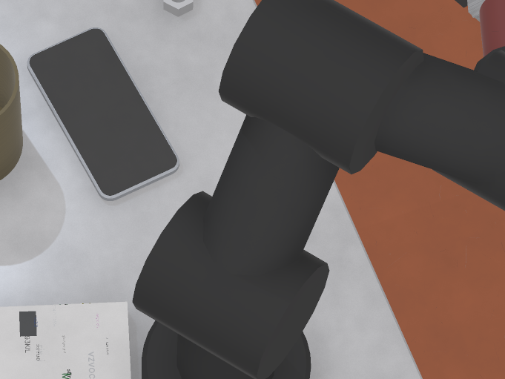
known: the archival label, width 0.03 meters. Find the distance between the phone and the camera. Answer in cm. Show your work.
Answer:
Physical size ≈ 7.5 cm
Edge pixels: (65, 135), (140, 92)
Apparent size = √((140 - 65)² + (135 - 92)²) = 86 px
Focal length ≈ 3320 px
Distance = focal length · physical size / apparent size = 3320 · 7.5 / 86 = 289.5 cm
